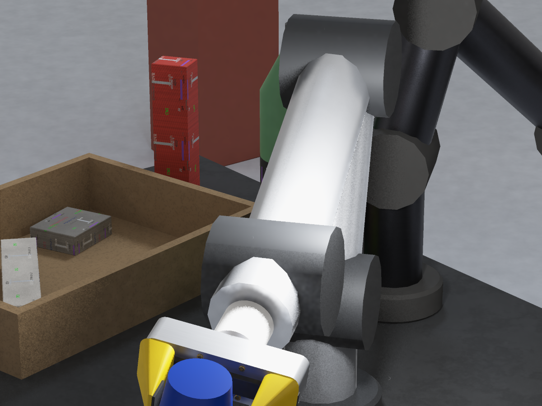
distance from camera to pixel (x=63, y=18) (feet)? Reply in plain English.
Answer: It's roughly 19.9 feet from the lens.
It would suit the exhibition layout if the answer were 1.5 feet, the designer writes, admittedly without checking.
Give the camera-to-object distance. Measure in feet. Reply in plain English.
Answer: 19.9 feet, roughly.
